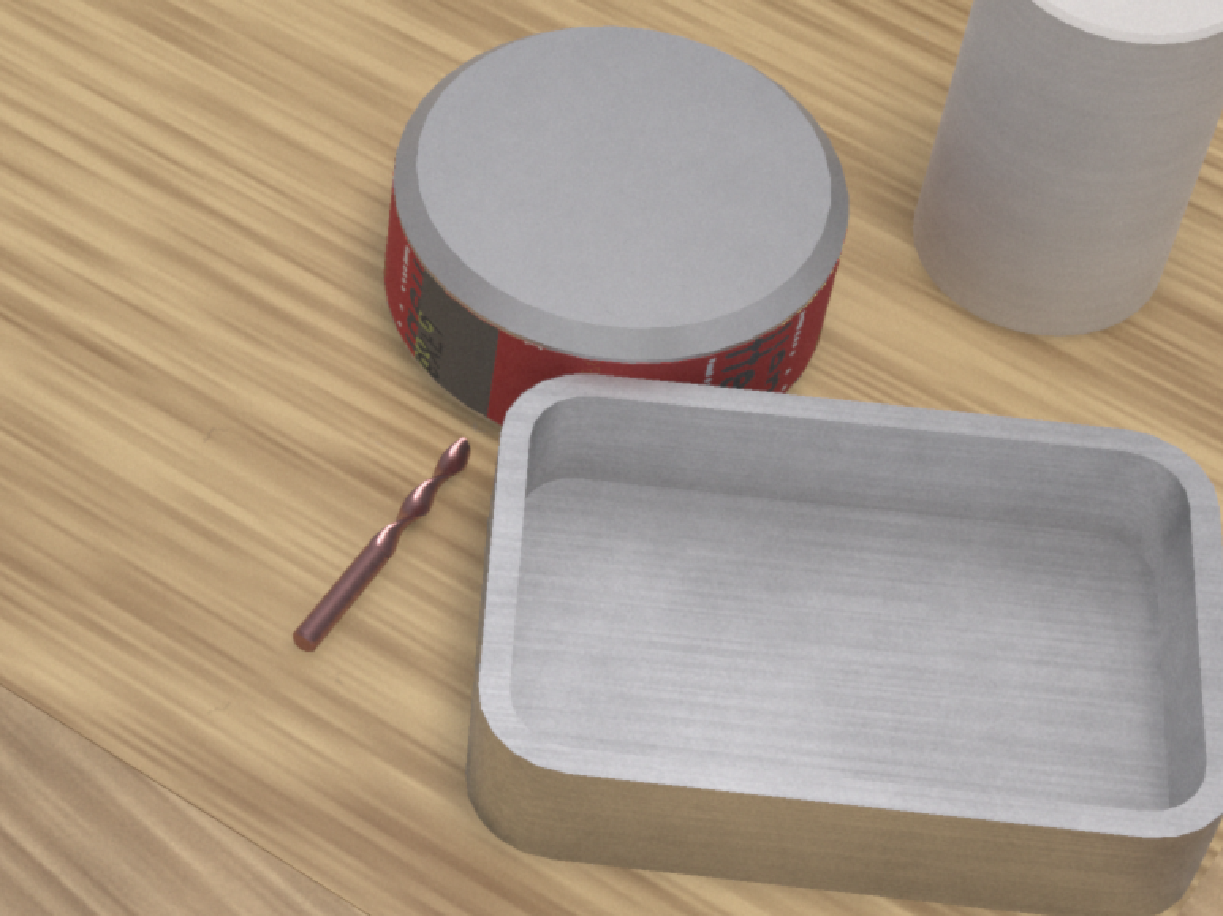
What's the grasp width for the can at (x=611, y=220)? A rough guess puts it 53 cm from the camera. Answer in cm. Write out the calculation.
Depth ~ 64.0 cm
Edge pixels: (386, 246), (846, 189)
Size in the image = sqrt((846 - 386)**2 + (246 - 189)**2) = 464 px
Focal length ~ 3450 px
Real size = depth * size in the image / focal length = 64.0 * 464 / 3450 = 8.6 cm
